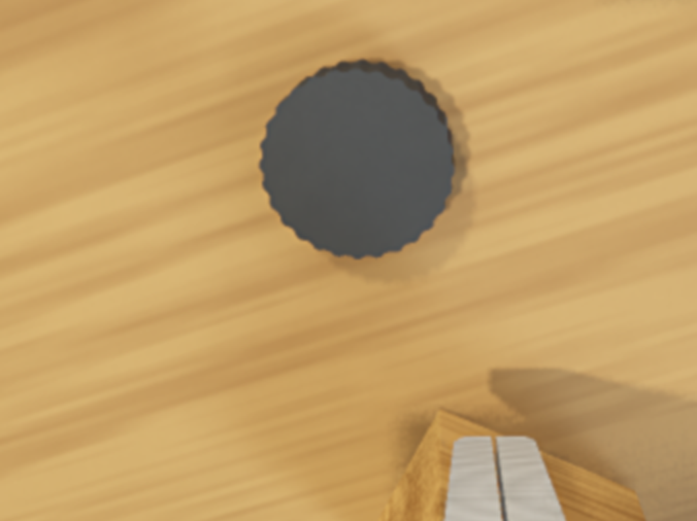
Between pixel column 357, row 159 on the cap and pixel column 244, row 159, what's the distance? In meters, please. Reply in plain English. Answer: My estimate is 0.024 m.
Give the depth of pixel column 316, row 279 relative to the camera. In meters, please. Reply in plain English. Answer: 0.149 m.
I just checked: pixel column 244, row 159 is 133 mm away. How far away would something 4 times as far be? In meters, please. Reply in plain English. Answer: Going by the figure you gave, it's 0.532 m.
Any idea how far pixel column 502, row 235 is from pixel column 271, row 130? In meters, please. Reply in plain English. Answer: It comes to 0.042 m.
